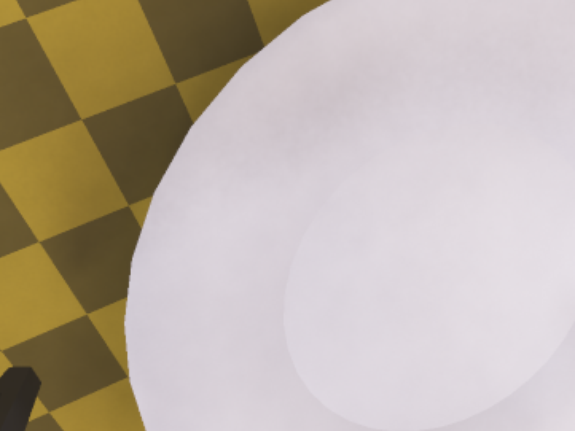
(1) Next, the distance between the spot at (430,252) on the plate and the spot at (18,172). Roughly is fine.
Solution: 9 cm
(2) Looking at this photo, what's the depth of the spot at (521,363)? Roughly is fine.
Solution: 15 cm
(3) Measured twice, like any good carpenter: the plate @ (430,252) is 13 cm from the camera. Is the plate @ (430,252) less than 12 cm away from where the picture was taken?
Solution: no
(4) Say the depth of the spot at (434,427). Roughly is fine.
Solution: 15 cm
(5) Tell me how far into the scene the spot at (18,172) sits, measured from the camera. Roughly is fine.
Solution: 11 cm
